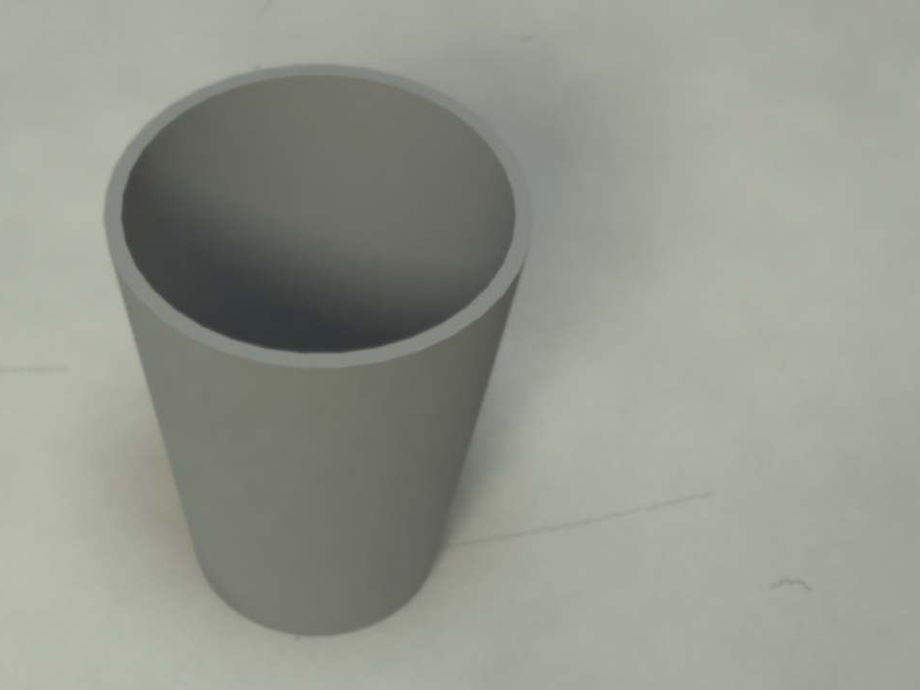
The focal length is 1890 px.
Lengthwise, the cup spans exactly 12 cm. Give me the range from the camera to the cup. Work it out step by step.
True size = 12.0 cm, as given
Opposite edges: (208, 582), (362, 68)
Size in pixels = √((362 − 208)² + (582 − 68)²) = 537 px
Distance from the camera = focal length × true size ÷ size in pixels = 1890 × 12.0 ÷ 537 = 42.2 cm
